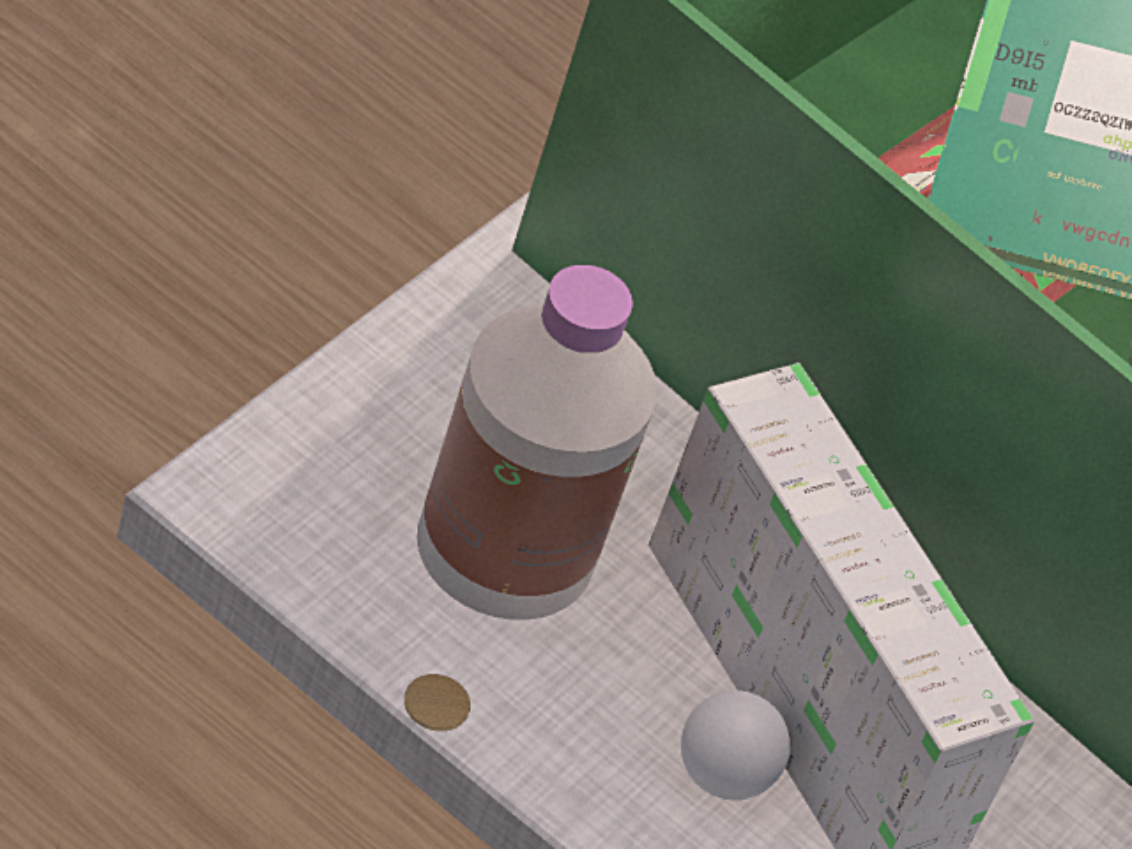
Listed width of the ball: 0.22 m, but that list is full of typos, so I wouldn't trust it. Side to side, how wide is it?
0.04 m
